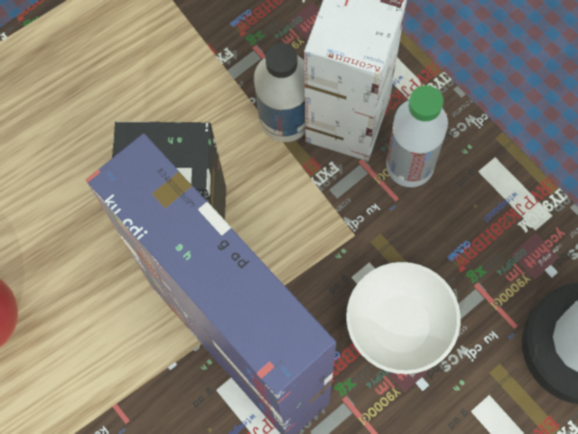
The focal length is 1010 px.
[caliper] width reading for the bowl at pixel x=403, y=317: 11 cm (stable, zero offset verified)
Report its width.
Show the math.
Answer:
Actual size = 11.0 cm (as stated)
Answer: 11.0 cm
